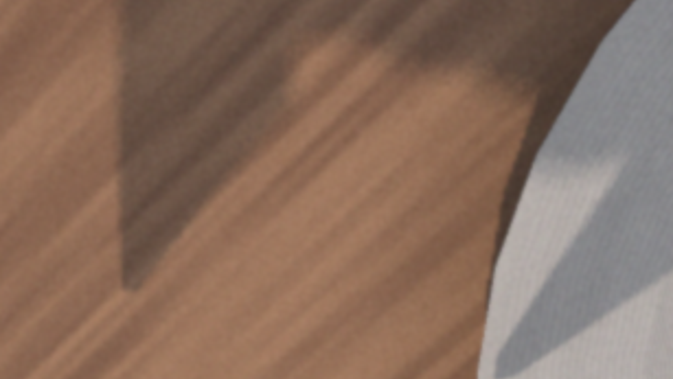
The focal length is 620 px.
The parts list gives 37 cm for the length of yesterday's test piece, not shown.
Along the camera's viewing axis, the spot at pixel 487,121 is 12.8 cm out.
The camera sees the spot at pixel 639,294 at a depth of 12.7 cm.
